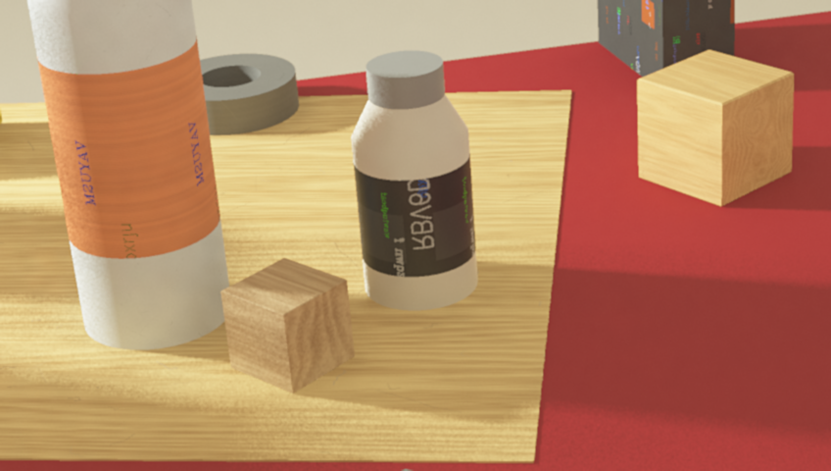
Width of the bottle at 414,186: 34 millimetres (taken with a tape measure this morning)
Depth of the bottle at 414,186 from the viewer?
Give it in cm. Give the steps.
Actual span ≈ 3.4 cm, as given
Endpoints: (355, 184), (471, 176)
Span in the image = √((471 − 355)² + (184 − 176)²) = 116 px
Focal length ≈ 1730 px
Depth = focal length × actual span ÷ span in the image = 1730 × 3.4 ÷ 116 = 50.7 cm
